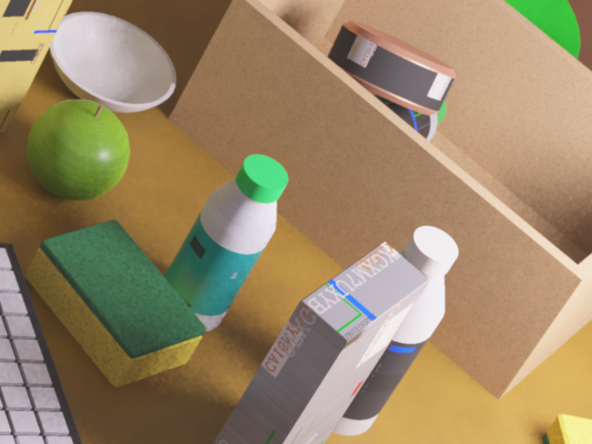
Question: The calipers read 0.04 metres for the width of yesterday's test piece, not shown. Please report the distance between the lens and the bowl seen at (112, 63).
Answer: Estimated at 2.02 metres.

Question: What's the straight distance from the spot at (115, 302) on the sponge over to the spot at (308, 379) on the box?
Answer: ~0.17 metres

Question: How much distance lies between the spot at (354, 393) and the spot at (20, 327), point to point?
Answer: It comes to 0.21 metres.

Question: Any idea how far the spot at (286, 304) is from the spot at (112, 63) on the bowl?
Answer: About 0.23 metres.

